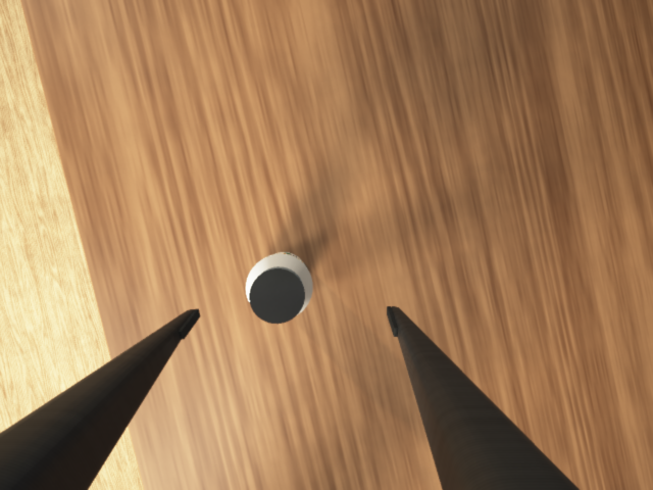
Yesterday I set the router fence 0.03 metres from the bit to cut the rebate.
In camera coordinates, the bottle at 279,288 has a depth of 0.148 metres.
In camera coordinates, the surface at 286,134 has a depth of 0.249 metres.
